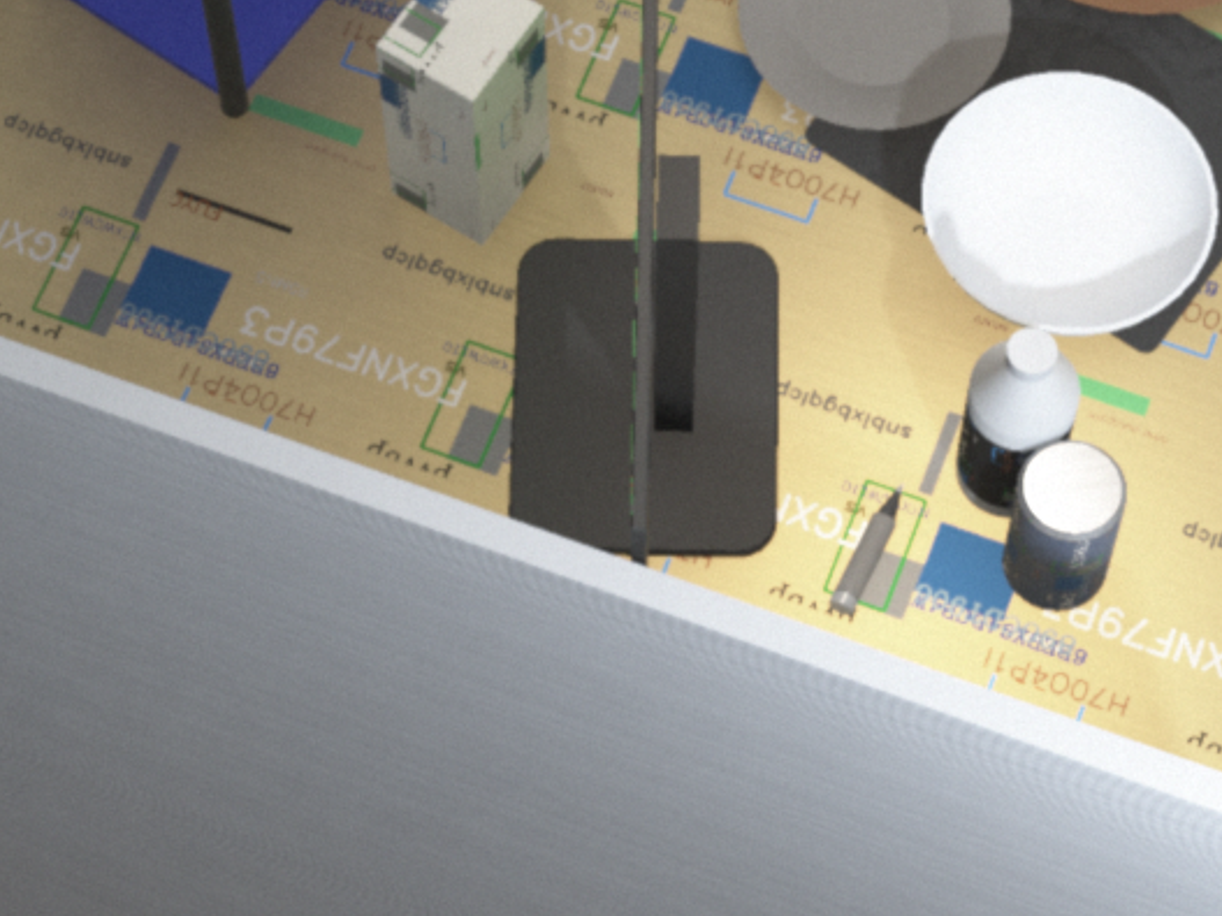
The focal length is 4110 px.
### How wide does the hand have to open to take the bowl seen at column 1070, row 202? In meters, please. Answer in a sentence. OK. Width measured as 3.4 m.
That 3.4 m doesn't fit this picture. I'd estimate 0.18 m.

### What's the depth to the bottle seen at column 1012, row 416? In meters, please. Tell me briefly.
Somewhere near 2.48 m.

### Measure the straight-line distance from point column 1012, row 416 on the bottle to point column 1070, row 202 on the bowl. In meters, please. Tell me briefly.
~0.25 m

